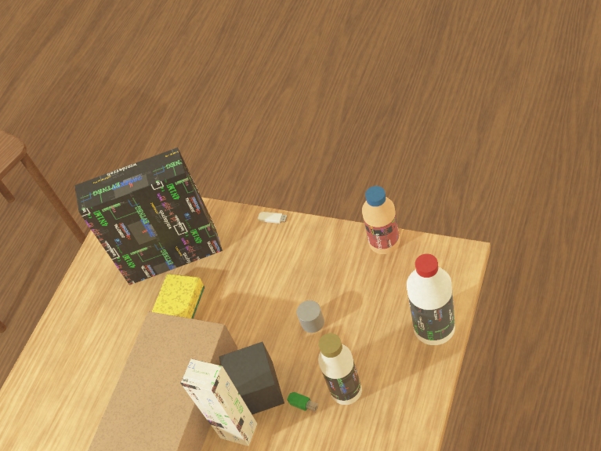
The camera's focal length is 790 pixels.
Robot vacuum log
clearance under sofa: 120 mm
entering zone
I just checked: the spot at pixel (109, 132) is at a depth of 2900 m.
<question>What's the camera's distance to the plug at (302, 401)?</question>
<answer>I'd say 1149 mm.</answer>
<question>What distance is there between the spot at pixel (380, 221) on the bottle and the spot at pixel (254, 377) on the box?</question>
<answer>roughly 306 mm</answer>
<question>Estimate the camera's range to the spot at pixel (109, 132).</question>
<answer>It looks closer to 2889 mm, so I'd double-check that 2900 m.</answer>
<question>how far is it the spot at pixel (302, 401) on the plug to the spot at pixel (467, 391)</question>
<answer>I'd say 1003 mm.</answer>
